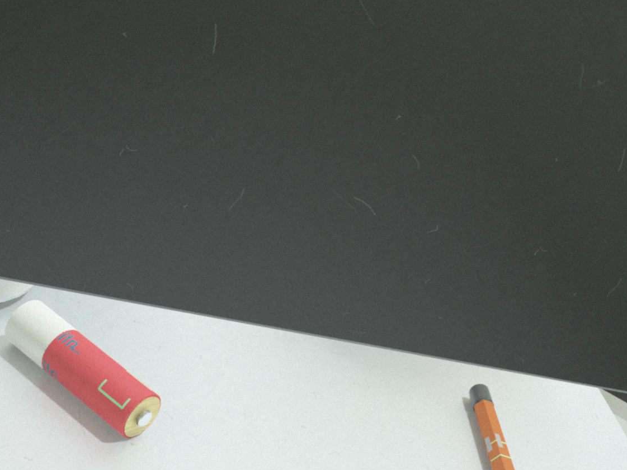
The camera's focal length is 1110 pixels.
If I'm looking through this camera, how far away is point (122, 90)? Around 178 mm.
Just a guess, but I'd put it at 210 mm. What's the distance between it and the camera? Looks like 178 mm.
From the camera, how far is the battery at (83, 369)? About 302 mm.
